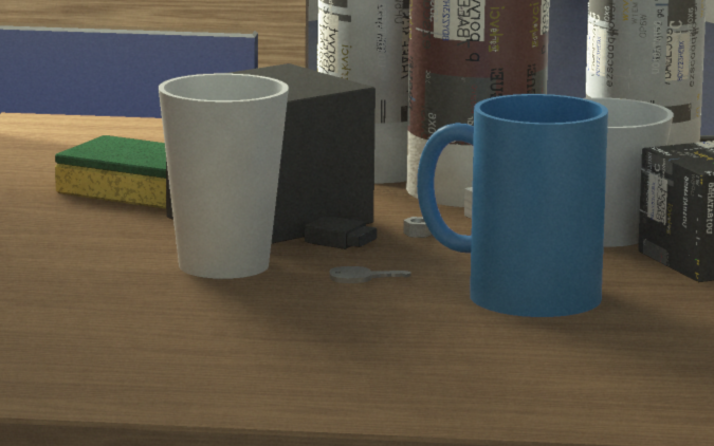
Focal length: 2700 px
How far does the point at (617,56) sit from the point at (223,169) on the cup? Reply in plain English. About 0.34 metres apart.
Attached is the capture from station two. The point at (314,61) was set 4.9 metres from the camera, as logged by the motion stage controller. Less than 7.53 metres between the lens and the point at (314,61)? Yes
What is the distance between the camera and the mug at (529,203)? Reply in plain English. 1.4 metres from the camera.
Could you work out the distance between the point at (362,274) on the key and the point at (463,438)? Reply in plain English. 0.26 metres
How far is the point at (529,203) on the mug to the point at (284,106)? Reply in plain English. Straight line: 0.15 metres.
